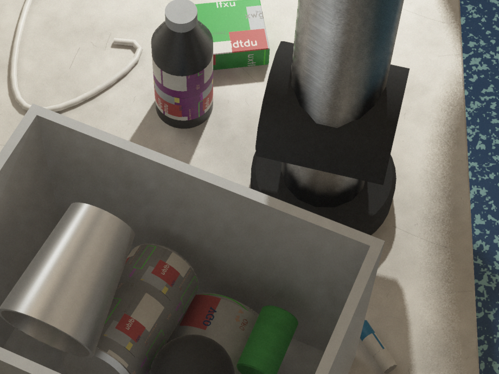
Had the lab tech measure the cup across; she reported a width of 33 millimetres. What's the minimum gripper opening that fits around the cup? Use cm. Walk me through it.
True span ≈ 3.3 cm (your figure)
No estimate is needed, so the answer is 3.3 cm.
